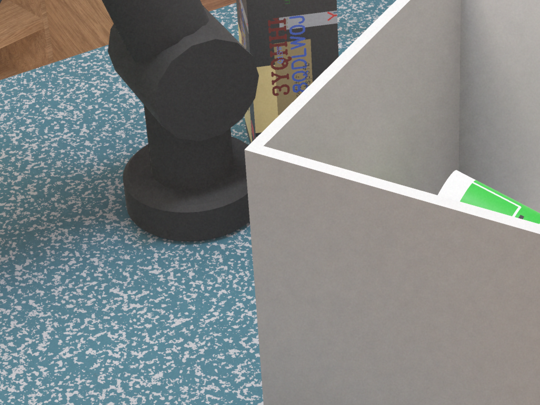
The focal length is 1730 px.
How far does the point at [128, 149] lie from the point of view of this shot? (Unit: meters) 1.458 m
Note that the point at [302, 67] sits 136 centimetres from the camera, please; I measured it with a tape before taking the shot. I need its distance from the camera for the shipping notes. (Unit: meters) 1.36 m
